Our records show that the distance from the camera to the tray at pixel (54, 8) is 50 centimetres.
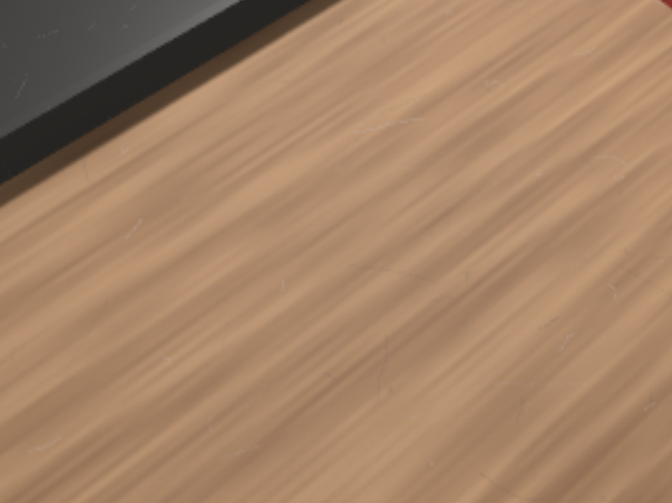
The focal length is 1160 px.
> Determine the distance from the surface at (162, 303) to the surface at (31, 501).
Around 8.5 centimetres.
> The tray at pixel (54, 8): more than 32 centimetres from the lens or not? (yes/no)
Yes.
